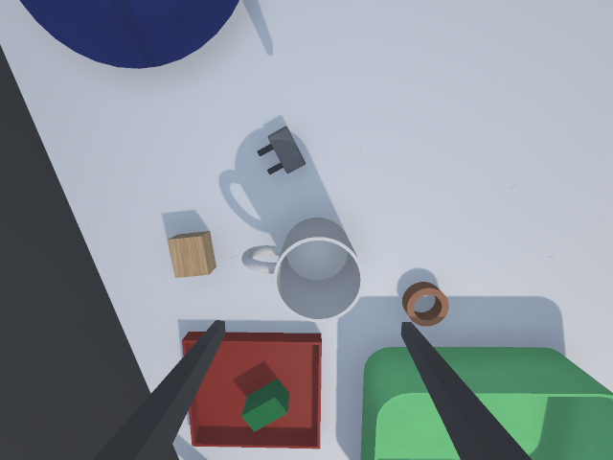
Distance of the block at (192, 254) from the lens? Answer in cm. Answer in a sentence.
The block at (192, 254) sits about 32.9 cm away.
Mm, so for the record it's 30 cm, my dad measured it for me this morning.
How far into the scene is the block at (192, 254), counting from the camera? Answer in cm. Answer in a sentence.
It's 30 cm.
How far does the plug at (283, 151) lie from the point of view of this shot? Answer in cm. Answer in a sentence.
The depth is 28.7 cm.
